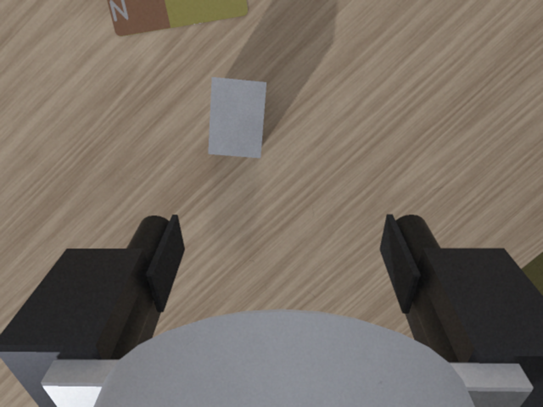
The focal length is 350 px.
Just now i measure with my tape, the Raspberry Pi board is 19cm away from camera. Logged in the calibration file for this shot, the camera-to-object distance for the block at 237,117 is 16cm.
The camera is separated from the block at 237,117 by 16cm.
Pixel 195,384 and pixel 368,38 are 20.2cm apart.
